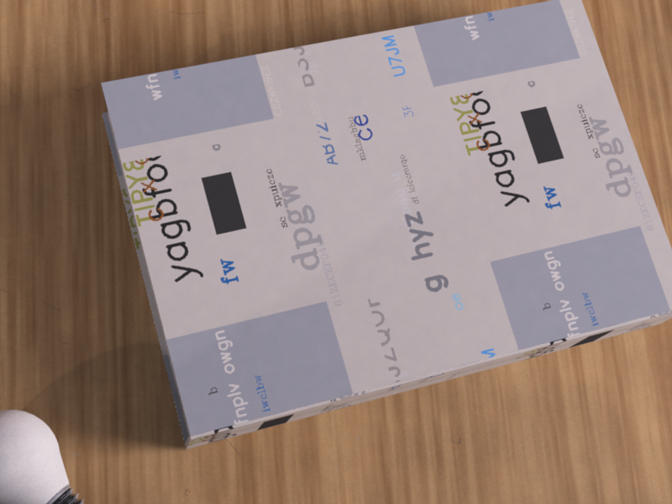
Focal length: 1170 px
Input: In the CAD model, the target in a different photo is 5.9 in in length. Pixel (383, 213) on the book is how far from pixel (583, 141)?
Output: 3.5 in
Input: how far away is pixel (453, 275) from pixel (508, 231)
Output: 1.2 in
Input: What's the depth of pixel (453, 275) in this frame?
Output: 17.4 in
